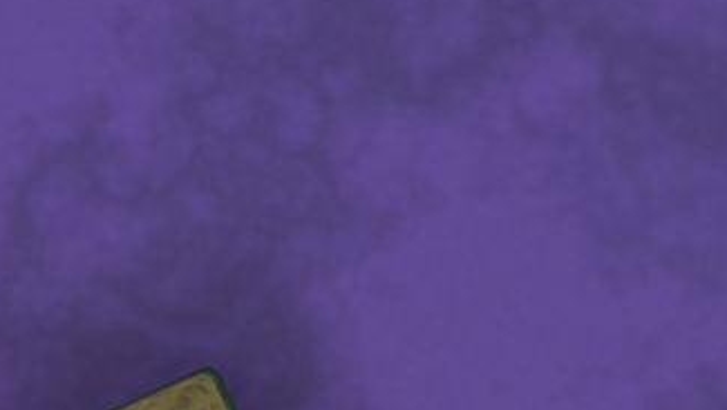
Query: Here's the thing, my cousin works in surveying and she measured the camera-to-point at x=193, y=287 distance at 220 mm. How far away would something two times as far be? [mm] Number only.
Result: 440
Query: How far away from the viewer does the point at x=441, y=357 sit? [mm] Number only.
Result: 219
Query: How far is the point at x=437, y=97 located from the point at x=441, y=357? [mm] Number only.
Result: 50
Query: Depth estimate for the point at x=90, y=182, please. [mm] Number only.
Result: 219
